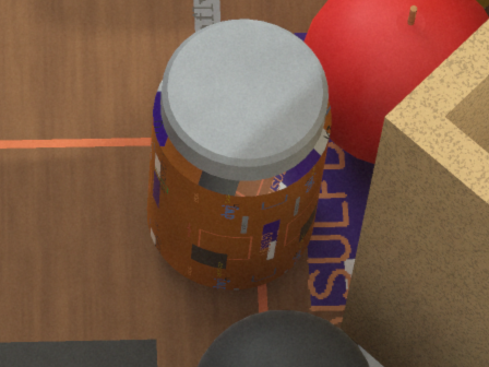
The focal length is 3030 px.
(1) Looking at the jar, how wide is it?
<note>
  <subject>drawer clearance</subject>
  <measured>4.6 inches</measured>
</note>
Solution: ~2.4 inches
